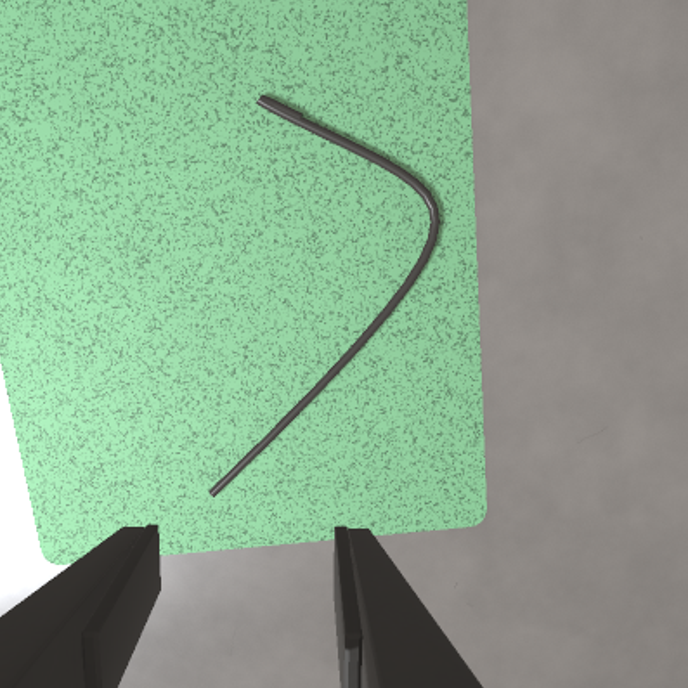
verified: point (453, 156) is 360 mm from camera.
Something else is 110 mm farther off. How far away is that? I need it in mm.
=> 470 mm
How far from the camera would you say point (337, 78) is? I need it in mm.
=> 349 mm
